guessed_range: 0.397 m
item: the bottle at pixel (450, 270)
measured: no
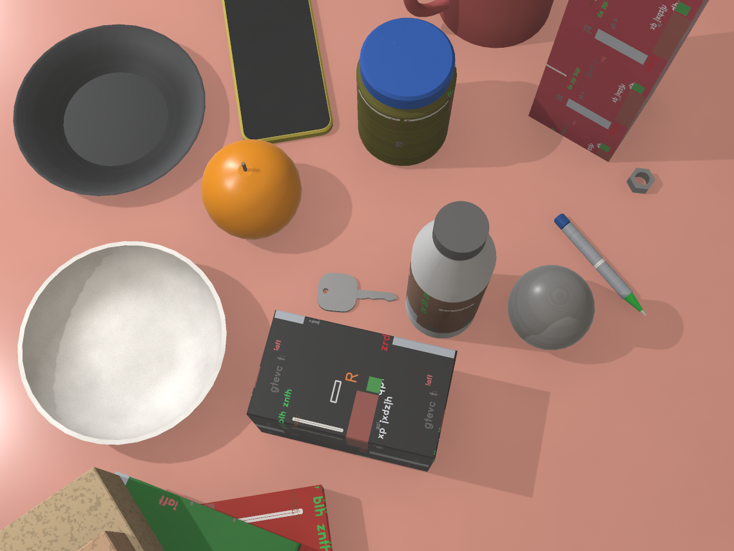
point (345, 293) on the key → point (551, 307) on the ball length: 0.145 m
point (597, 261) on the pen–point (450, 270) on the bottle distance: 0.168 m
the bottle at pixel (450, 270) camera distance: 0.491 m
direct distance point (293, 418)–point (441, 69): 0.239 m
